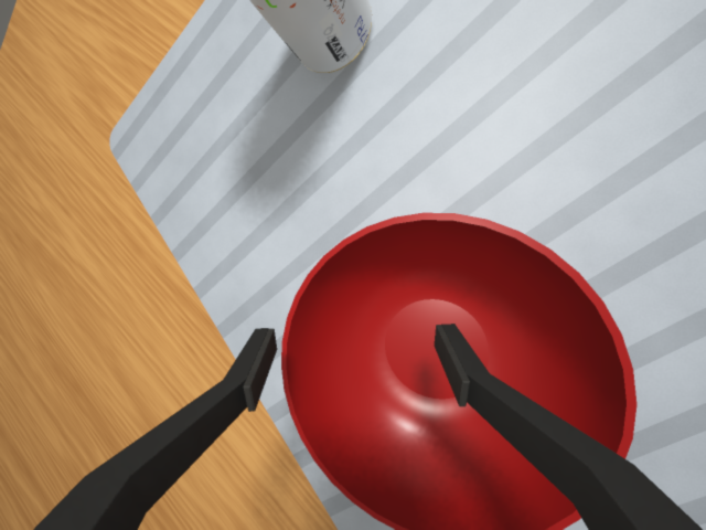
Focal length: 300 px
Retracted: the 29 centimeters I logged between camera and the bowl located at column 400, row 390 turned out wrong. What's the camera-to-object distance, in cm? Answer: Roughly 18.2 centimeters.
